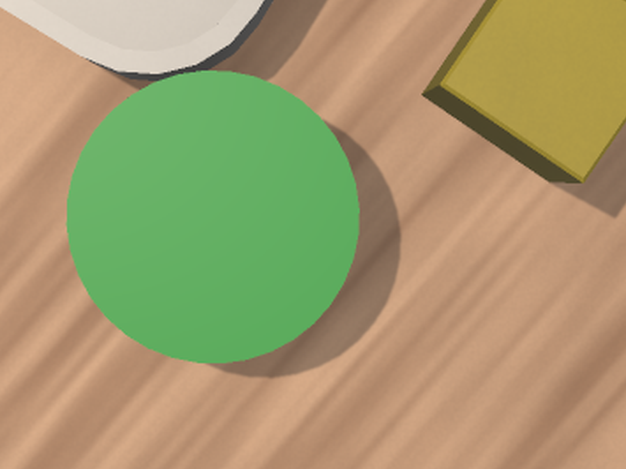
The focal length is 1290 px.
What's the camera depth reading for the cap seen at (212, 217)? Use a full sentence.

The cap seen at (212, 217) sits 0.234 meters from the camera.

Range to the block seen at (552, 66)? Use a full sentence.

The range from the camera to the block seen at (552, 66) is 0.228 meters.

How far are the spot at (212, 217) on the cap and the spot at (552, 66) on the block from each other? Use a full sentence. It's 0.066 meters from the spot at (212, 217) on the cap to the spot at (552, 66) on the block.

The spot at (212, 217) on the cap and the spot at (552, 66) on the block are 0.066 meters apart.

